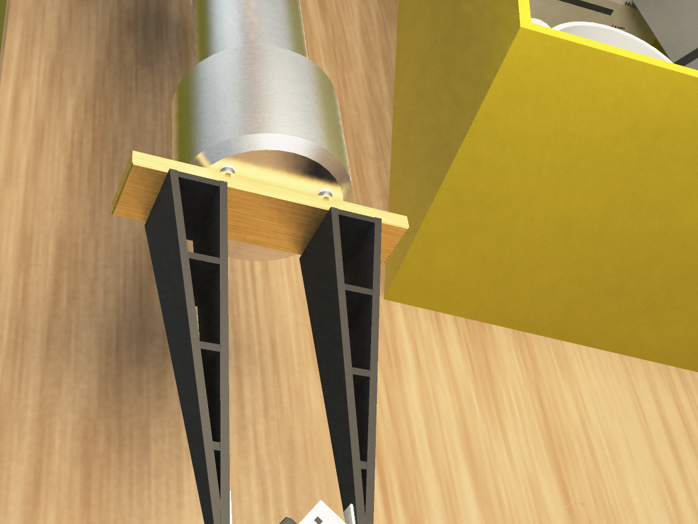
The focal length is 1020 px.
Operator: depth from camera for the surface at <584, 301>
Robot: 50 centimetres.
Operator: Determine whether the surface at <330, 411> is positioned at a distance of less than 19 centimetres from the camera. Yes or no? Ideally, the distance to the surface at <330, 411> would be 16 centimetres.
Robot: No.
